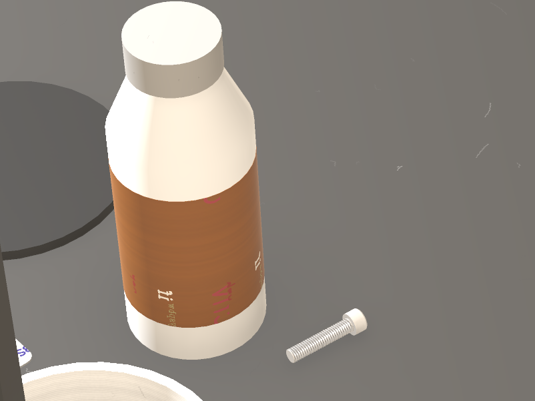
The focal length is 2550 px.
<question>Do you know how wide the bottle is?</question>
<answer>I'd estimate 4.5 cm.</answer>
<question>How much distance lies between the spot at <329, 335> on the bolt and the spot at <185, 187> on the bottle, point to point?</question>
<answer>About 8.2 cm.</answer>
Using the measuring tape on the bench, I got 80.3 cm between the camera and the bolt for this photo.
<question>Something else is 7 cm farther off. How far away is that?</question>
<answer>Going by the figure you gave, it's 87.3 cm.</answer>
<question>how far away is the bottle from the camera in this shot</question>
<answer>That's 75.3 cm.</answer>
